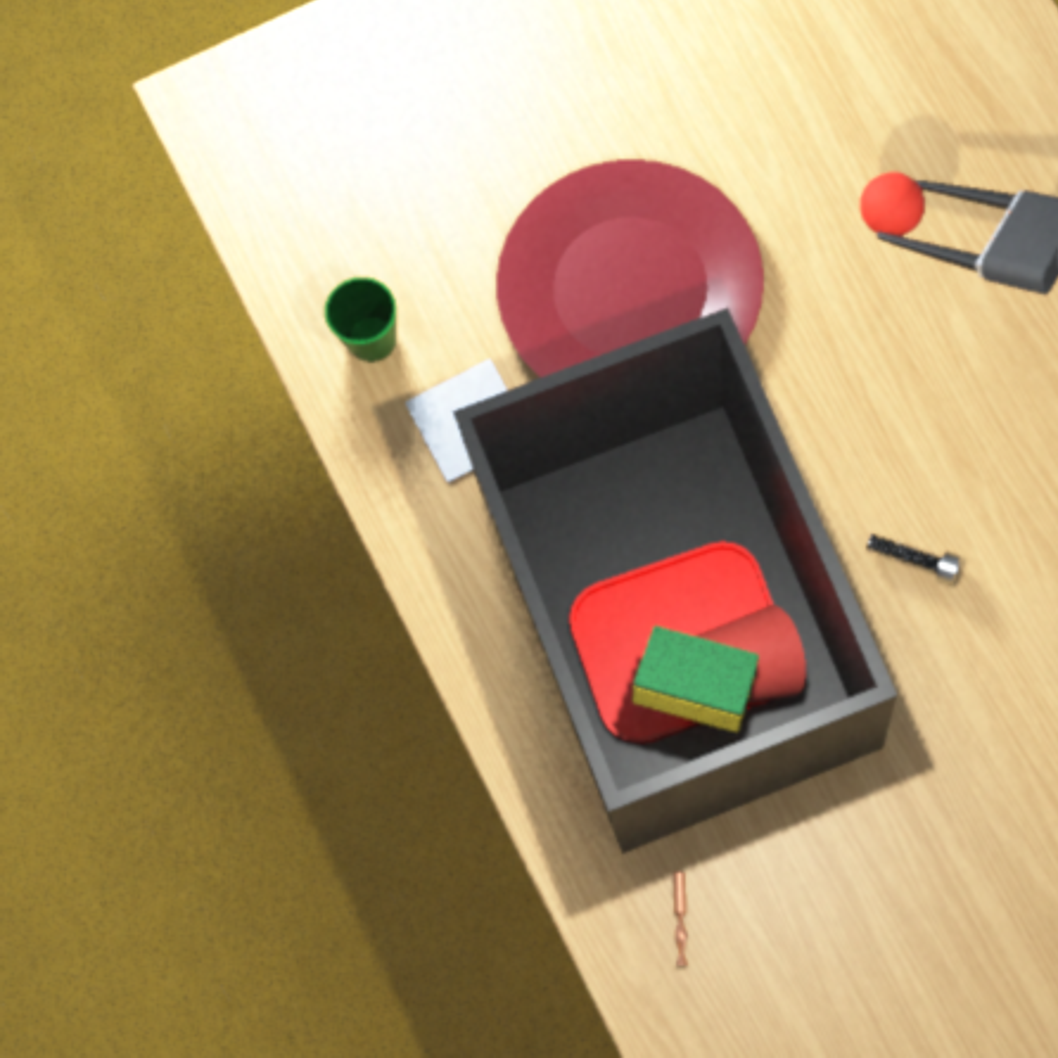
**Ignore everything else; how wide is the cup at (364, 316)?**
About 0.08 m.

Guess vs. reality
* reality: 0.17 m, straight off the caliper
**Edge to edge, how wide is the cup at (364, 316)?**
0.17 m.

